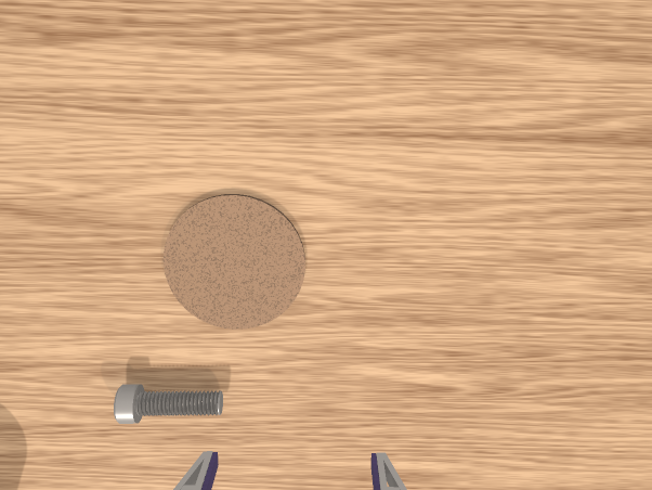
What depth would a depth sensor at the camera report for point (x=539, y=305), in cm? Depth: 35 centimeters.
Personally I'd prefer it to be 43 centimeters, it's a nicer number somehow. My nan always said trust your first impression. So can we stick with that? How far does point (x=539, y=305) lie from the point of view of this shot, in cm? The depth is 35 centimeters.
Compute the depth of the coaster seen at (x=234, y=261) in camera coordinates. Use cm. The camera is 34 centimeters from the coaster seen at (x=234, y=261).
